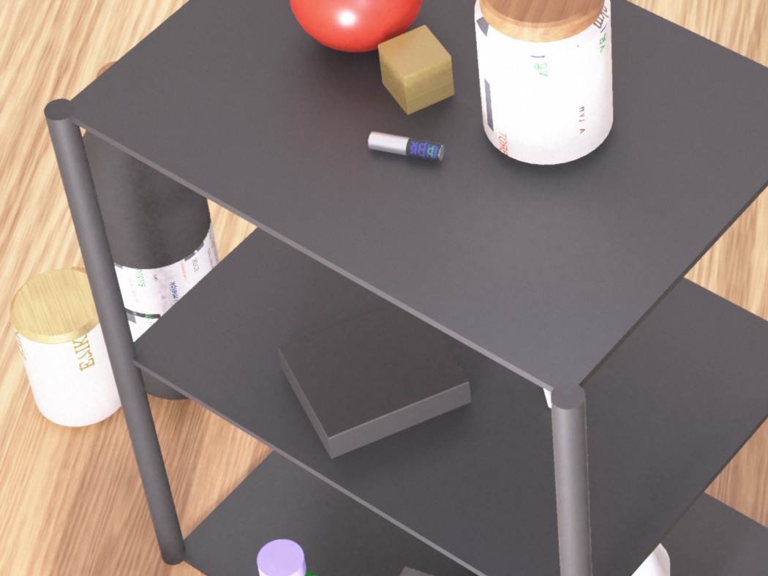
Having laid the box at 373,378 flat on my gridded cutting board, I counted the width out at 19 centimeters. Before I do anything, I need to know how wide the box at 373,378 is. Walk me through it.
Actual size ~ 19.0 cm (as stated)
No estimate is needed, so the answer is 19.0 cm.
